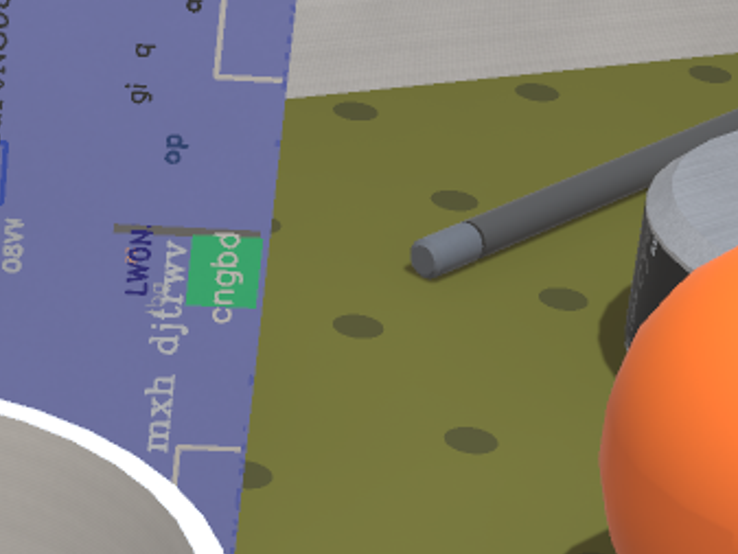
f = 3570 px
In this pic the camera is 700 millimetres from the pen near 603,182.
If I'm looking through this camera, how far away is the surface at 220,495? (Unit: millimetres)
459
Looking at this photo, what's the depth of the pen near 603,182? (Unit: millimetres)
700
